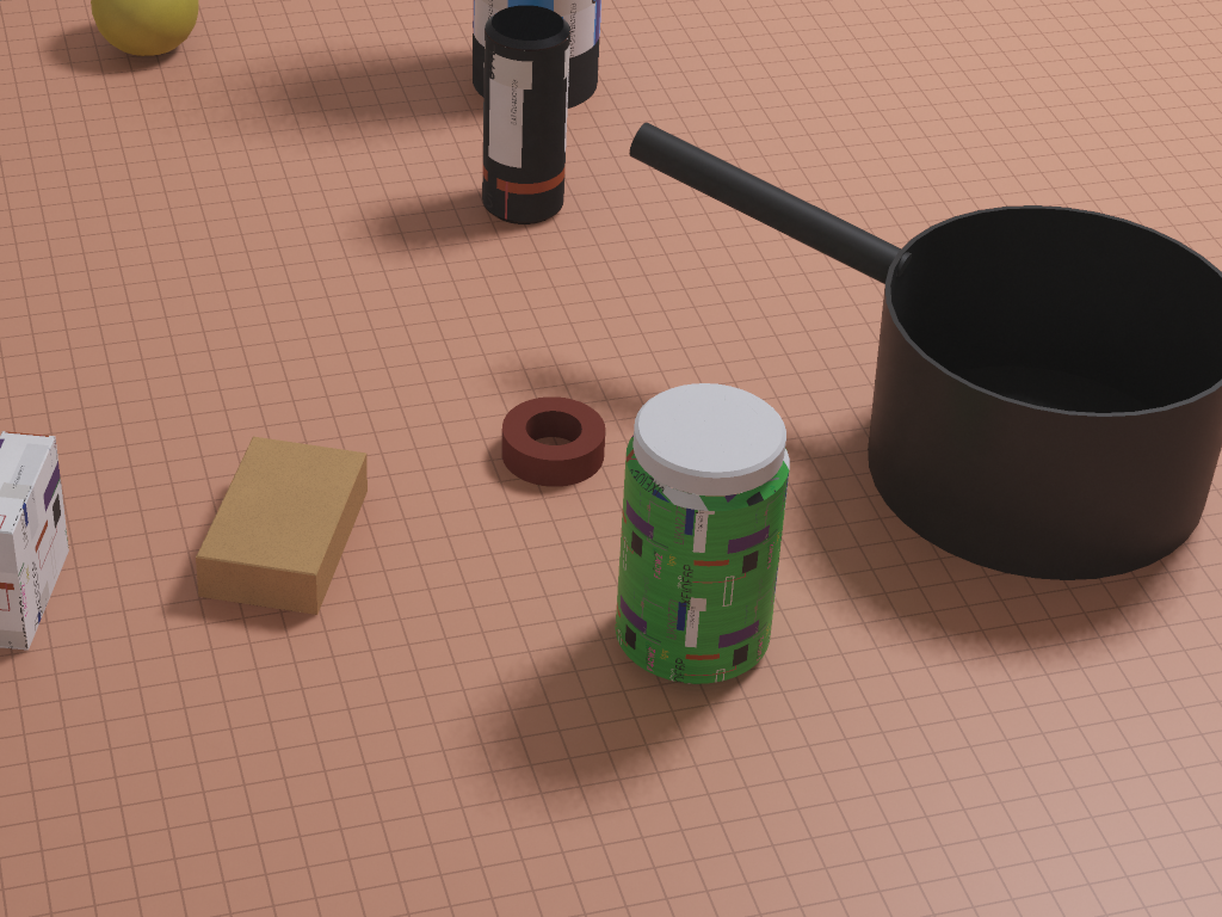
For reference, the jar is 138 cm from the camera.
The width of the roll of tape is 6 cm.
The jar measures 9 cm across.
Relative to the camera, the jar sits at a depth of 138 cm.
